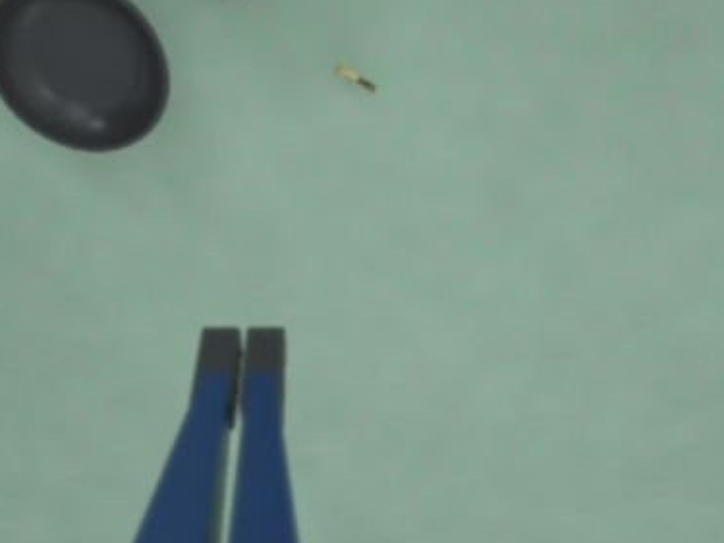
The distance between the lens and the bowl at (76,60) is 29cm.
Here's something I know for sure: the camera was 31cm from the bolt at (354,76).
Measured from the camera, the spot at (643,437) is 53.3cm away.
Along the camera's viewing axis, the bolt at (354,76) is 31cm out.
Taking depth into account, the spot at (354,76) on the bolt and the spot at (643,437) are 40cm apart.
